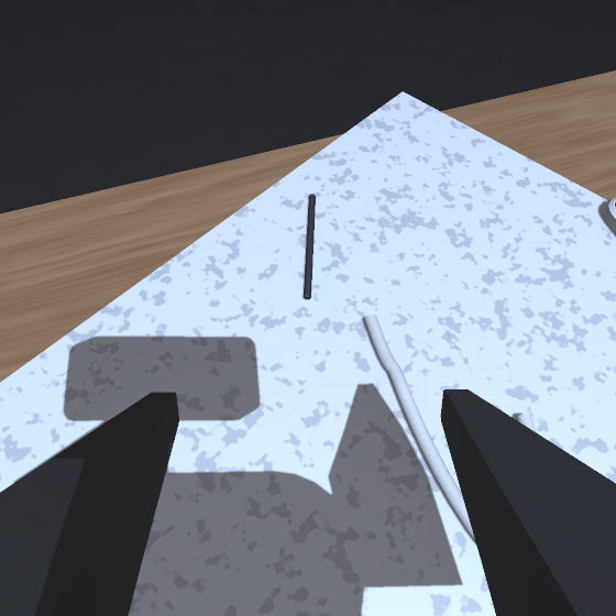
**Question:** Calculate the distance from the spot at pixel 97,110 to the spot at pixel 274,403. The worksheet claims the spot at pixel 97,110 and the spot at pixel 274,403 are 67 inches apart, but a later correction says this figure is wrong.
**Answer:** About 58.9 inches.

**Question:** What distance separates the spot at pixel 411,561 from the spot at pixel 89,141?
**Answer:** About 57.2 inches.

